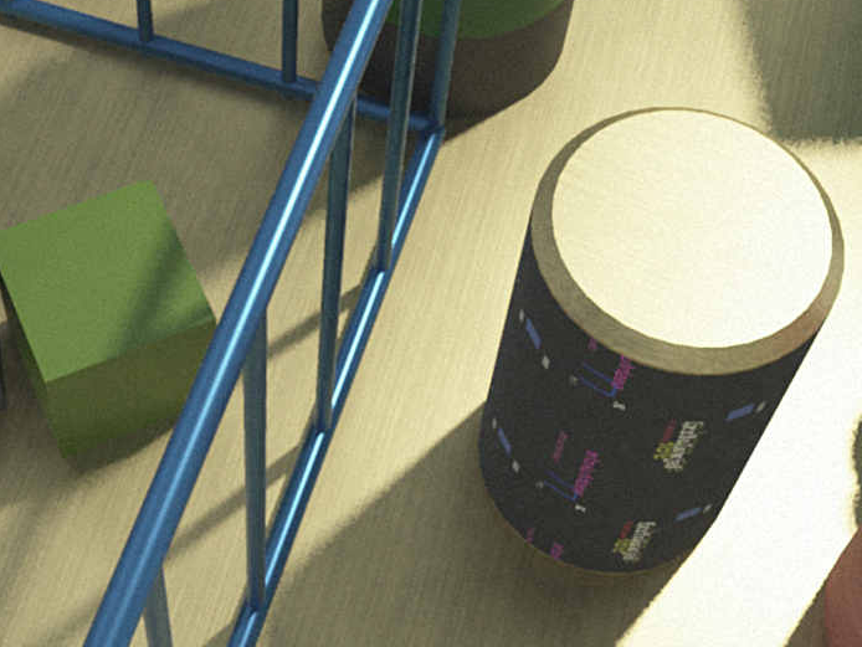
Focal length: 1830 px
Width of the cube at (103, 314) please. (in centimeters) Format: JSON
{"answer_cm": 5}
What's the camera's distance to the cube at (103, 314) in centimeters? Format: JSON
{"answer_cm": 46.3}
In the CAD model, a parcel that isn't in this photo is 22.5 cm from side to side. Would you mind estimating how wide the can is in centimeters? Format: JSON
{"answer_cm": 6.4}
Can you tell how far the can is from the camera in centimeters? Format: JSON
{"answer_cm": 37.2}
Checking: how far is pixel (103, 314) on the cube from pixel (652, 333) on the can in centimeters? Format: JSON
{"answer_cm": 14.8}
